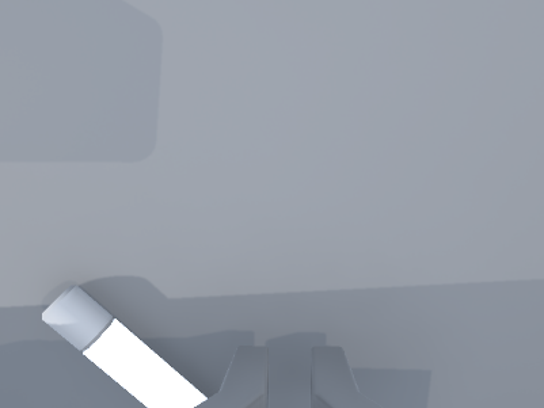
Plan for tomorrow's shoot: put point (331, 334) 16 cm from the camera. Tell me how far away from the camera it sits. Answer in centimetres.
The depth of point (331, 334) is 14 cm.
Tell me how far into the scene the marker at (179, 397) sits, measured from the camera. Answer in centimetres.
Along the camera's viewing axis, the marker at (179, 397) is 14 cm out.
